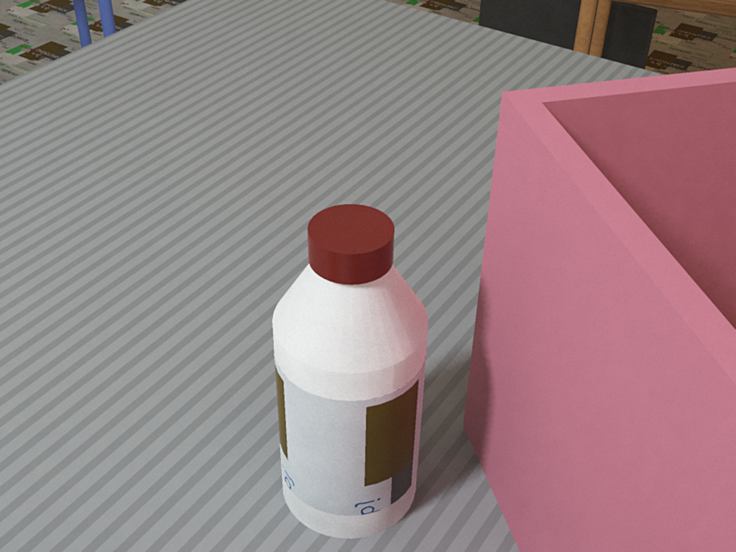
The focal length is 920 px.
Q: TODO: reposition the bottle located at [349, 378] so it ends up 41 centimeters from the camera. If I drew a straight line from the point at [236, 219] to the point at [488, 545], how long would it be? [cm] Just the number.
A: 26.4
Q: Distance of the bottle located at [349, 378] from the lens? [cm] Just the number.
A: 31.9
